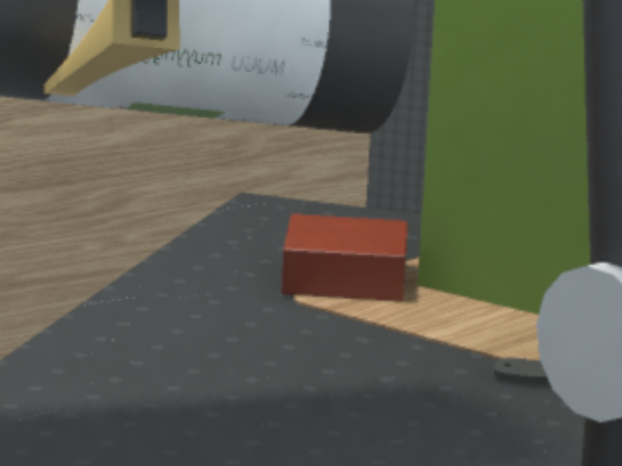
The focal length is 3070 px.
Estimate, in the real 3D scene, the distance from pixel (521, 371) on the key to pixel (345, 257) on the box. approximately 5.9 inches
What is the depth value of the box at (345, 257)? approximately 62.1 inches
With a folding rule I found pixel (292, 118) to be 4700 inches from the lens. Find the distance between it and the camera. About 54.1 inches, going by the photo. Is 4700 inches a typo?
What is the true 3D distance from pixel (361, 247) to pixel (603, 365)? approximately 20.1 inches
